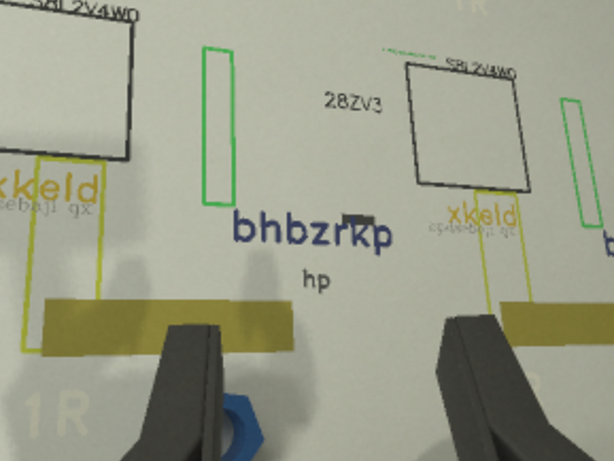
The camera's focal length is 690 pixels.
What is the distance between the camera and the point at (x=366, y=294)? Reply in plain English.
The point at (x=366, y=294) sits 27.2 cm from the camera.

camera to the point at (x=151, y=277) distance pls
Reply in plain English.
The point at (x=151, y=277) has a depth from the camera of 24.1 cm.

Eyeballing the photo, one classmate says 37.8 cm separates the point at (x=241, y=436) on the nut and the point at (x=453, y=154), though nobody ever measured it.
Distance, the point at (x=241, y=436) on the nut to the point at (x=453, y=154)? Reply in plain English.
Straight-line distance, the point at (x=241, y=436) on the nut to the point at (x=453, y=154): 15.1 cm.

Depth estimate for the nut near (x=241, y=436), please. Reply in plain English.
The nut near (x=241, y=436) has a depth from the camera of 23.3 cm.

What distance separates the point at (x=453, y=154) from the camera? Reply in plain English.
The z-distance from the camera to the point at (x=453, y=154) is 30.4 cm.

